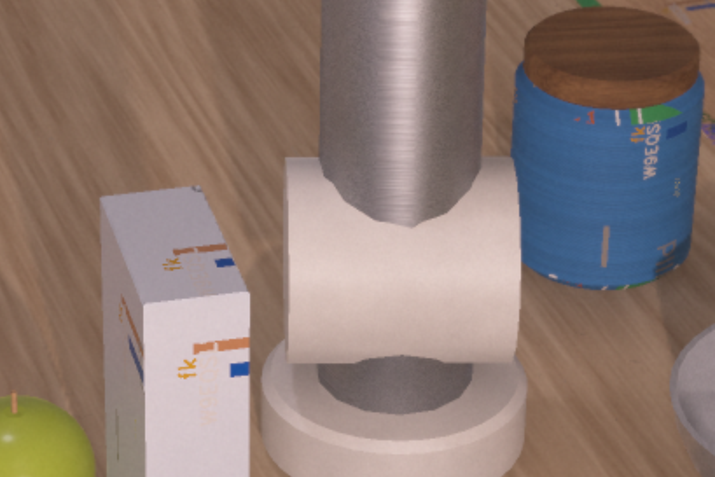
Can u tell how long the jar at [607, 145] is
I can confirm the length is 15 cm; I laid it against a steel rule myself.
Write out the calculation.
Physical size ≈ 15.0 cm (from the question)
No estimate is needed, so the answer is 15.0 cm.
